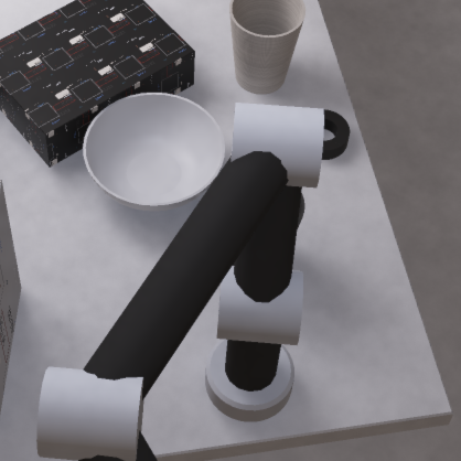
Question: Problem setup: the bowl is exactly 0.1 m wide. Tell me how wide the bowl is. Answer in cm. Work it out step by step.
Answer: Physical size = 10.0 cm (your figure)
No estimate is needed, so the answer is 10.0 cm.
